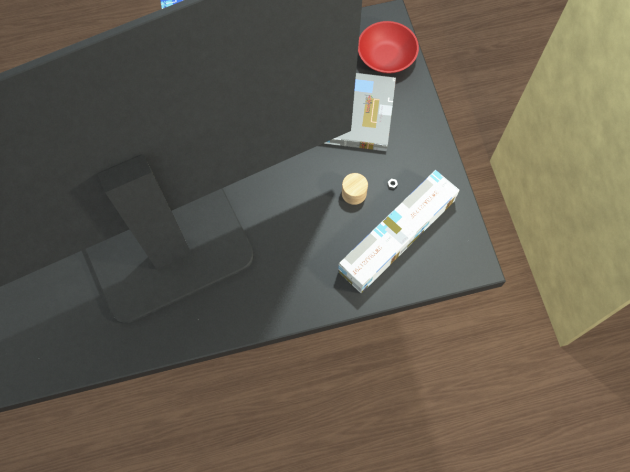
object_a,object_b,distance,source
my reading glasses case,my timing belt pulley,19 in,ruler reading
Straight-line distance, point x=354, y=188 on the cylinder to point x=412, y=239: 4.5 in.
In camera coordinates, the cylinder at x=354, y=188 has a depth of 41.9 in.
